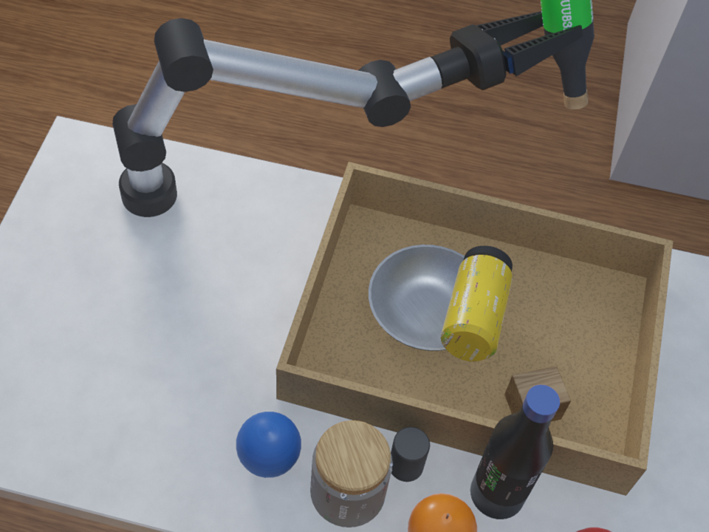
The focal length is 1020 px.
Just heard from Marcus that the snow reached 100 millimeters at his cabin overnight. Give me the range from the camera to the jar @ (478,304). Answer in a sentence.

It's about 1113 millimeters away.

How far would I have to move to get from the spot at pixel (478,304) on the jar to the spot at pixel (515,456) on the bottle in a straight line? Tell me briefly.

Just about 197 millimeters.

